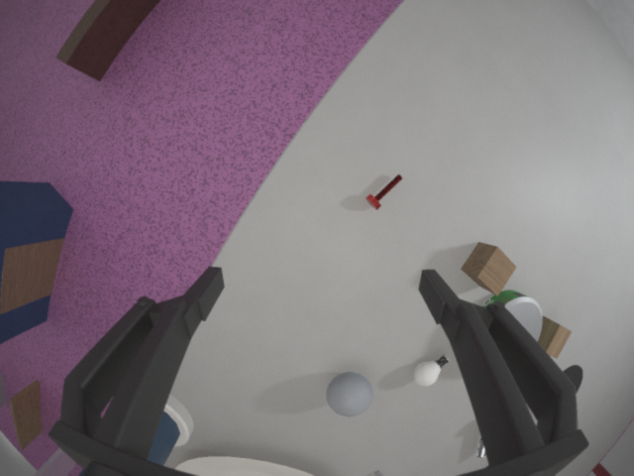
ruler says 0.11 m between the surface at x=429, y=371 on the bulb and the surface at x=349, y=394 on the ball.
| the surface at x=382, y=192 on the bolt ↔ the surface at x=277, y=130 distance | 1.107 m |
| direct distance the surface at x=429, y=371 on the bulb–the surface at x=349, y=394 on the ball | 0.11 m |
